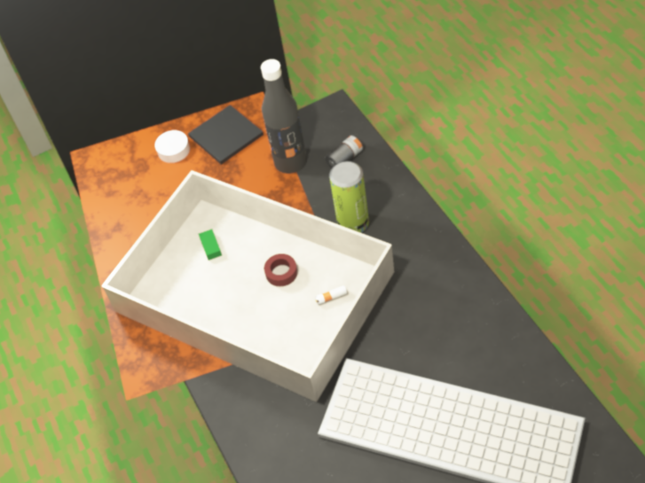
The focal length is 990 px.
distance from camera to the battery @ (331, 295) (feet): 5.2
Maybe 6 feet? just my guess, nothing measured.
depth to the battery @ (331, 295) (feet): 5.2
